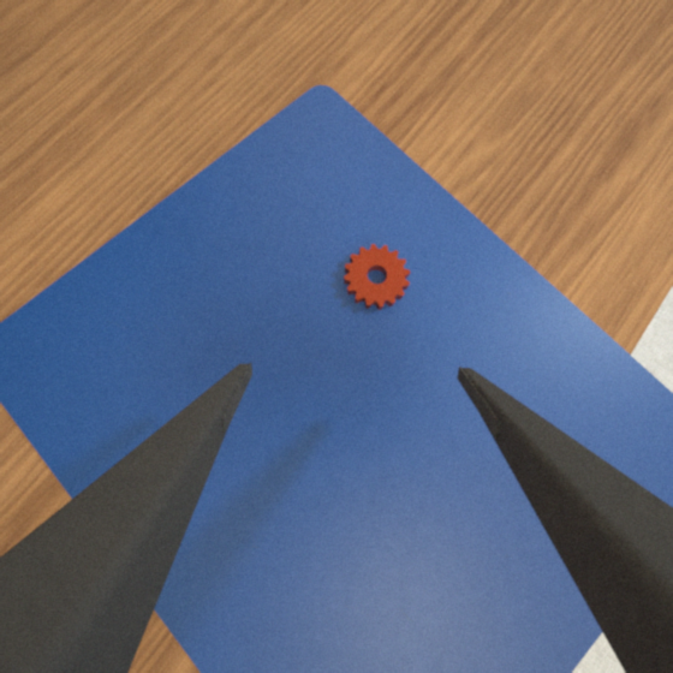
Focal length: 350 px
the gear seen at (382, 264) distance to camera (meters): 0.218
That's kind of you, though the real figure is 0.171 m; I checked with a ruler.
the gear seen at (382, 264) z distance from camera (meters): 0.171
